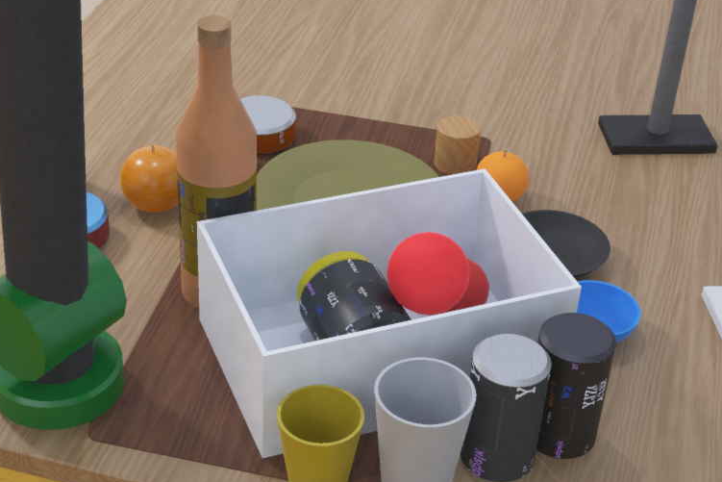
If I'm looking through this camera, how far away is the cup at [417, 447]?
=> Roughly 1093 mm.
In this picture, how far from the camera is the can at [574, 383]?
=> Roughly 1153 mm.
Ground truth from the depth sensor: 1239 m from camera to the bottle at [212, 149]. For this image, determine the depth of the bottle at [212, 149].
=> That 1239 m doesn't fit this picture. I'd estimate 1239 mm.
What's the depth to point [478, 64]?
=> Roughly 1785 mm.
